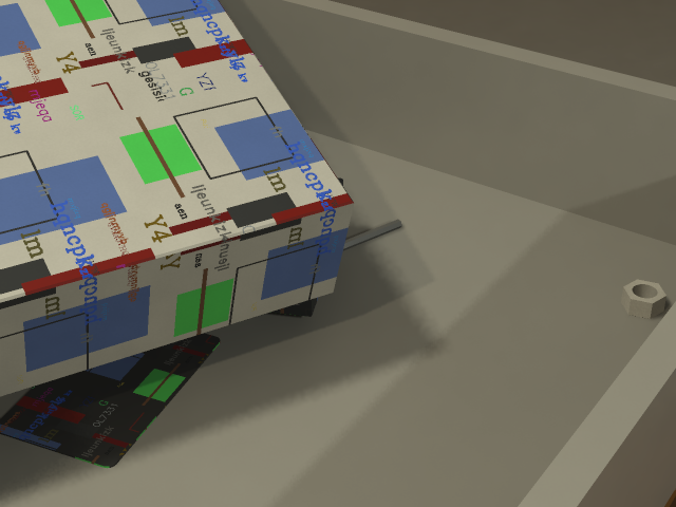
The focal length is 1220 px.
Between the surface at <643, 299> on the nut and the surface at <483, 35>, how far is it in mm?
Just about 1962 mm.
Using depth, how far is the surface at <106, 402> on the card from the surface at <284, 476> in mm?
Somewhere around 82 mm.
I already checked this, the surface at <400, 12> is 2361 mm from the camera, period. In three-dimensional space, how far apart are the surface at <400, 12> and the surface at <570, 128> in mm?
Straight line: 1868 mm.
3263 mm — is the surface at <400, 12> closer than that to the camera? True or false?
true
